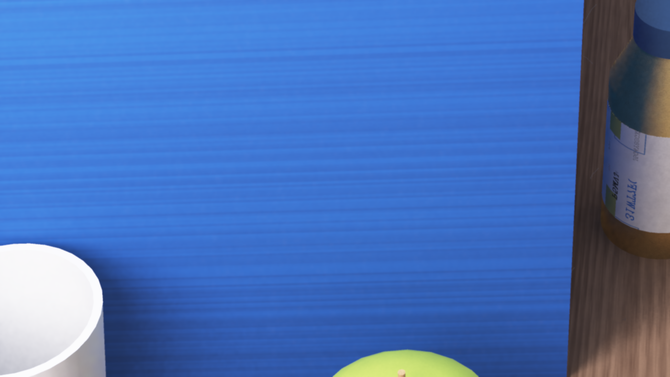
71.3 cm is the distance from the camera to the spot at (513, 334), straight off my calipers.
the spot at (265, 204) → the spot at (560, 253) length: 11.9 cm
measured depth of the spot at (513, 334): 71.3 cm
